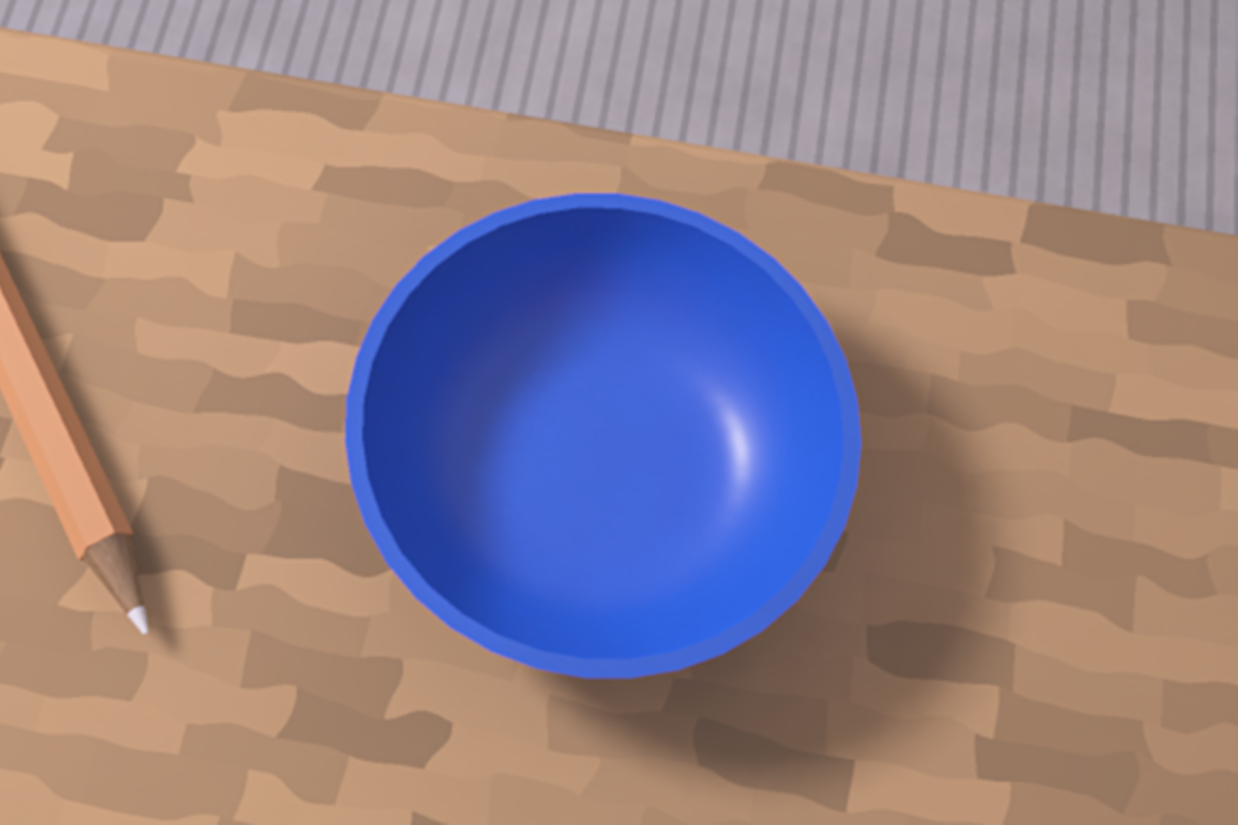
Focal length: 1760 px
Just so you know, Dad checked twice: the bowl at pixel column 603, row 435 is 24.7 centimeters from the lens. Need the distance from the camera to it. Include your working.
Distance = 24.7 cm (as stated)
There's nothing to calculate: the depth is 24.7 cm.
